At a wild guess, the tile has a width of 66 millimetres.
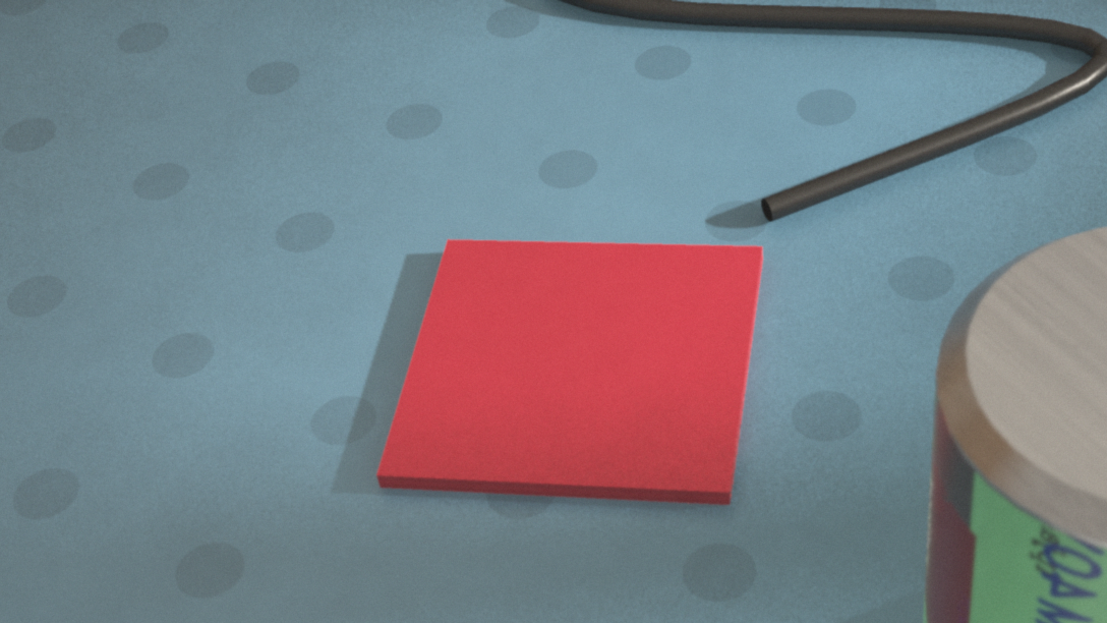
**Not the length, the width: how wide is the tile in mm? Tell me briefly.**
The span of the tile from edge to edge is 82 millimetres.

